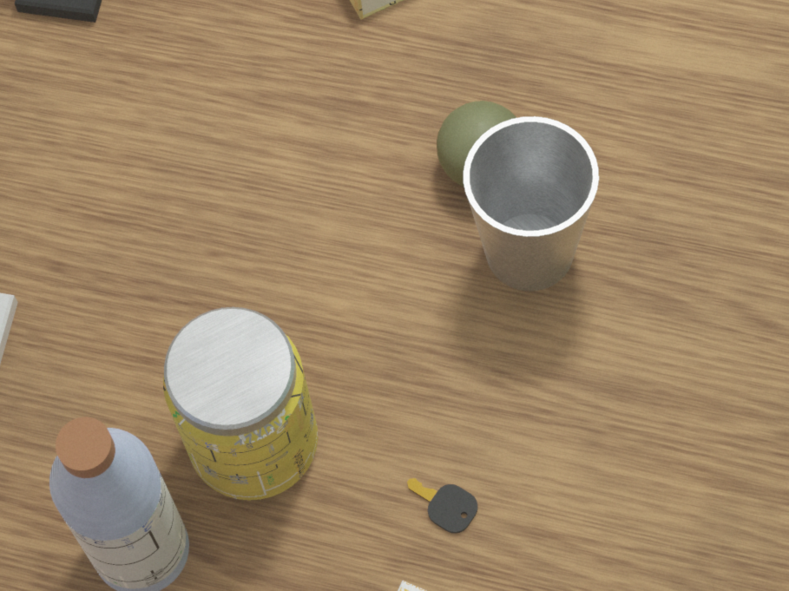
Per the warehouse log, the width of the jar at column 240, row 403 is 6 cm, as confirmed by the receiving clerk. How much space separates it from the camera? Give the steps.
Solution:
True span ≈ 6.0 cm (as stated)
Edge pixels: (178, 429), (305, 376)
Span in pixels = √((305 - 178)² + (429 - 376)²) = 138 px
Focal length ≈ 2110 px
Distance from the camera = focal length · true span / span in pixels = 2110 · 6.0 / 138 = 91.7 cm
